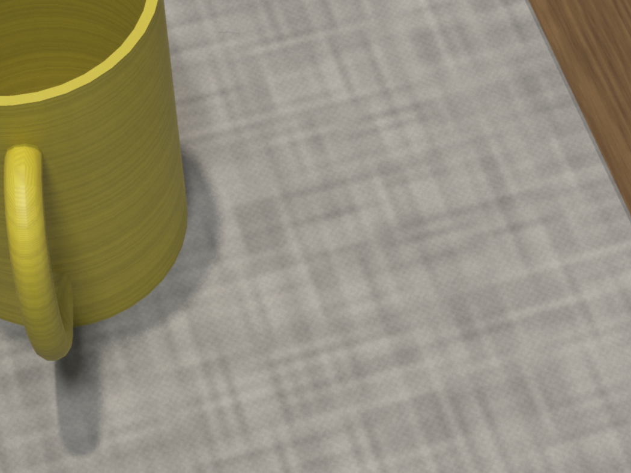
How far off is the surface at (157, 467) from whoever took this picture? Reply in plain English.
Along the camera's viewing axis, the surface at (157, 467) is 0.523 m out.
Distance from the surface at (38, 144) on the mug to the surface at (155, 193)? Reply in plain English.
Measured in 3D, the distance from the surface at (38, 144) on the mug to the surface at (155, 193) is 0.06 m.
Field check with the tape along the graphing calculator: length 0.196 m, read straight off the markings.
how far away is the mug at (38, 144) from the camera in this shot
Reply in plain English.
Measured from the camera, the mug at (38, 144) is 0.467 m away.
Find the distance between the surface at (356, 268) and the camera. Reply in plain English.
The camera sees the surface at (356, 268) at a depth of 0.559 m.
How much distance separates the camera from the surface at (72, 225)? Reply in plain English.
The surface at (72, 225) sits 0.502 m from the camera.
